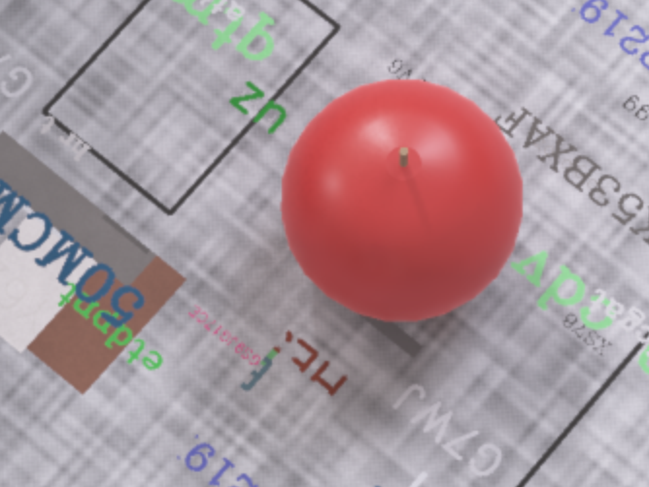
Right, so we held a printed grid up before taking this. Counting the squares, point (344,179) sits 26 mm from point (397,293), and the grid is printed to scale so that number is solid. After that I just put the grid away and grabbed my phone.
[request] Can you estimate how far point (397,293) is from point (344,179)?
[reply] 26 mm
